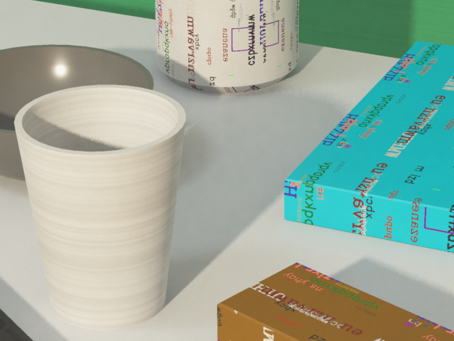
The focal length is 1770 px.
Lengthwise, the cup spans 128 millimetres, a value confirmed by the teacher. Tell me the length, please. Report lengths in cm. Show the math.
Physical size = 12.8 cm (your figure)
No estimate is needed, so the answer is 12.8 cm.
